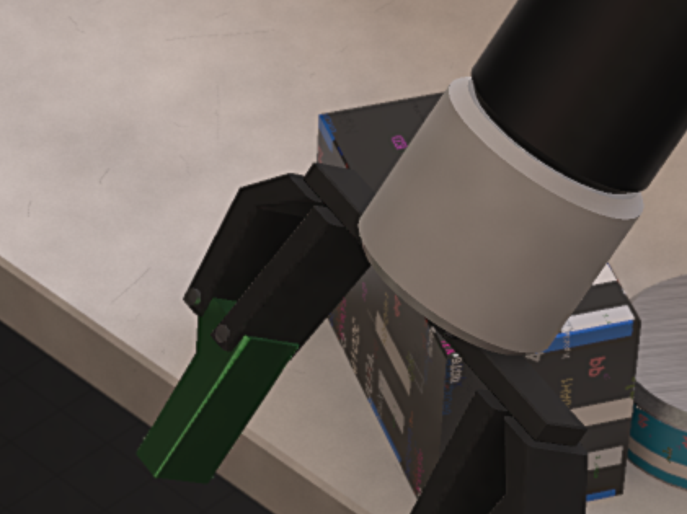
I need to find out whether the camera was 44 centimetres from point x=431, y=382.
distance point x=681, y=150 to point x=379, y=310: 19 centimetres
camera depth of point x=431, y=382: 146 centimetres
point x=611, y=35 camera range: 104 centimetres
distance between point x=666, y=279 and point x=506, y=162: 49 centimetres
